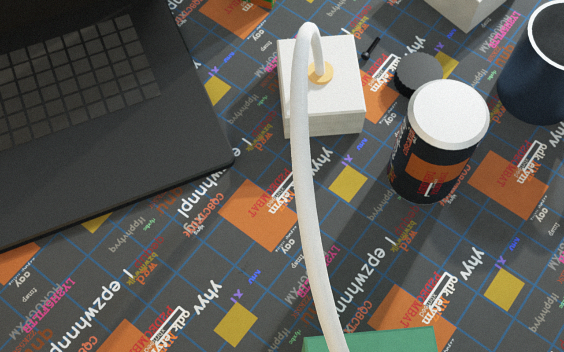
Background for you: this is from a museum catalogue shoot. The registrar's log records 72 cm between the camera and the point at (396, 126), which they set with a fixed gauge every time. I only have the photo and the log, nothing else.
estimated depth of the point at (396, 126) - 72 cm
